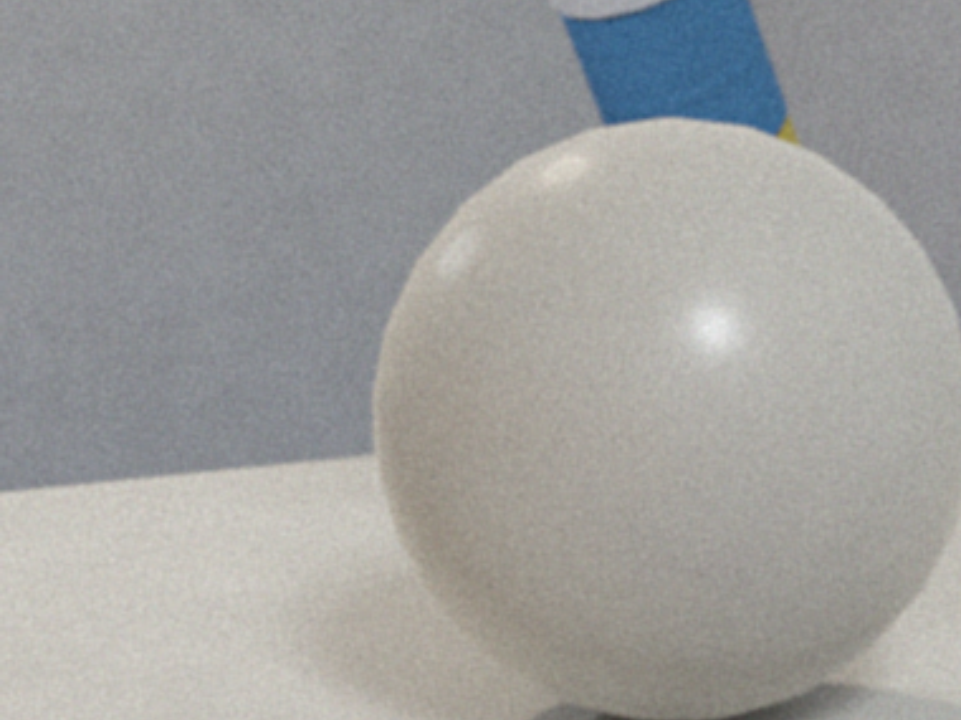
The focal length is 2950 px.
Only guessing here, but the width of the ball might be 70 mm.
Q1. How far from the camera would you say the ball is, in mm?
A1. Around 296 mm

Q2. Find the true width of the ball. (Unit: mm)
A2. Around 64 mm

